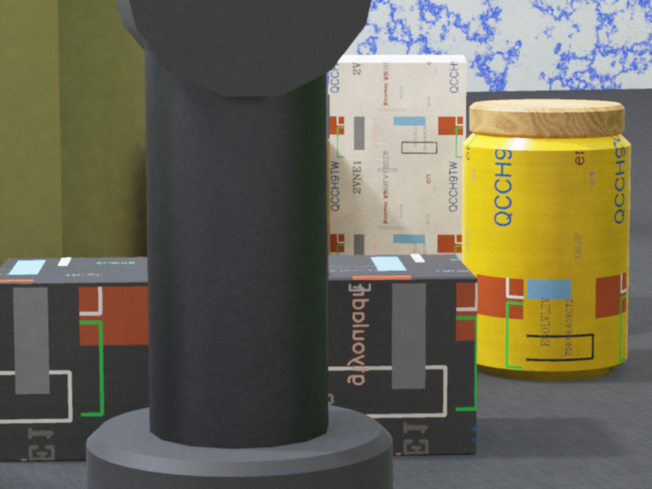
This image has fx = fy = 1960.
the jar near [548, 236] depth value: 93.7 centimeters.
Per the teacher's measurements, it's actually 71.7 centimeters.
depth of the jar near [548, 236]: 71.7 centimeters.
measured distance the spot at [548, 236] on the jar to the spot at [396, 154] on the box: 12.2 centimeters.
